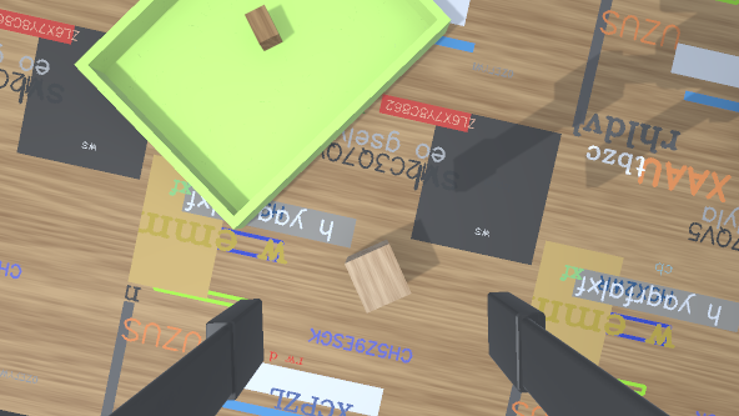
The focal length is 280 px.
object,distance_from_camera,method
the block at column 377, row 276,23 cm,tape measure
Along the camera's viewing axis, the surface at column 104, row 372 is 26.3 cm out.
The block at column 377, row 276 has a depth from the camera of 23 cm.
